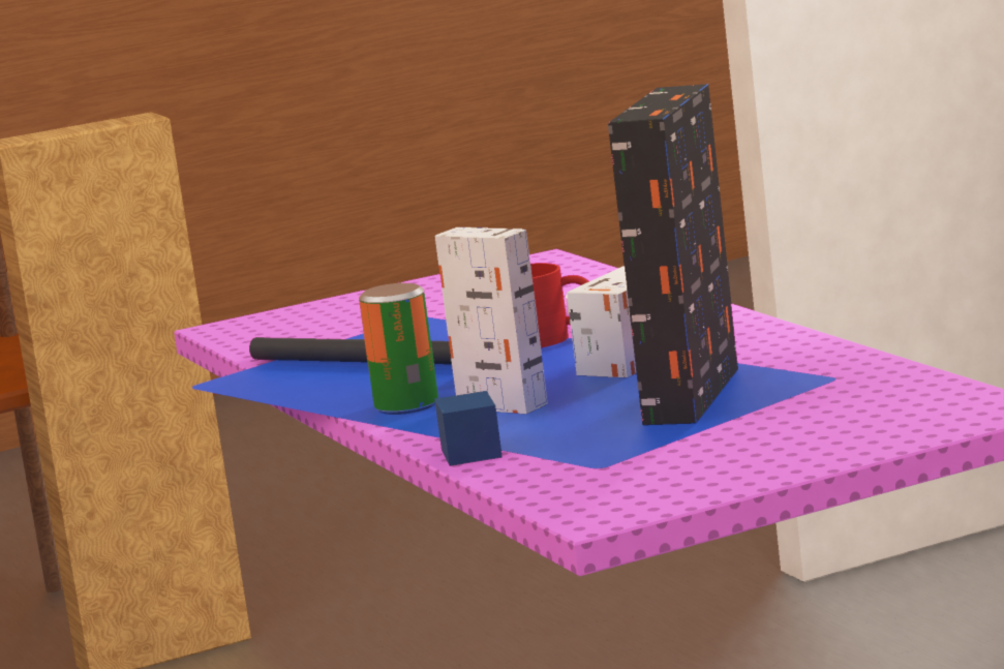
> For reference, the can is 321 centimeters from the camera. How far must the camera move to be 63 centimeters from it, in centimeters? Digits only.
258
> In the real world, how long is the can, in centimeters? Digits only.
16
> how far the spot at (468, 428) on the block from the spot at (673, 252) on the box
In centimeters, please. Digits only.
31
